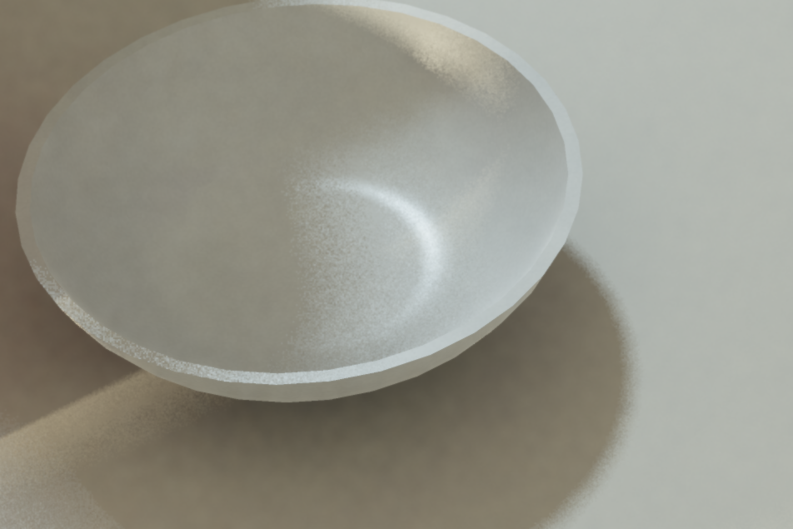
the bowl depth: 25.9 inches
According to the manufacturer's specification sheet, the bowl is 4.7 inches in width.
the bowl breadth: 4.7 inches
